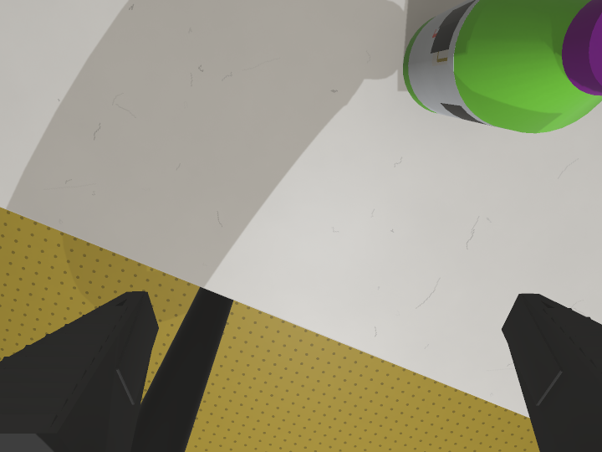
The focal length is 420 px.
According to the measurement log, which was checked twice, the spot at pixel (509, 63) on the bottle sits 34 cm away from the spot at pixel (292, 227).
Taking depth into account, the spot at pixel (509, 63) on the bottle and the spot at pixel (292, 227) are 34 cm apart.
